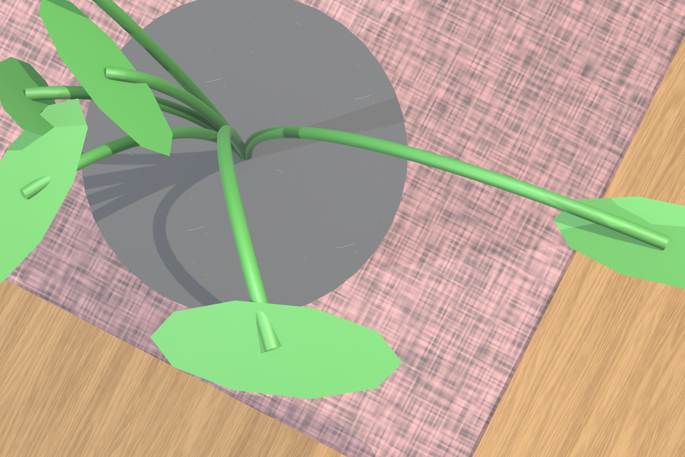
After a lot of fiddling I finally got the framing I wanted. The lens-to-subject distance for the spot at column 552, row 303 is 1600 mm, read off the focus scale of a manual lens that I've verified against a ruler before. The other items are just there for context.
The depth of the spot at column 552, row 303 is 1600 mm.
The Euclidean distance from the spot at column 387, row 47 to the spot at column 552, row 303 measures 725 mm.
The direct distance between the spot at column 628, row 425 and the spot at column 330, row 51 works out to 898 mm.
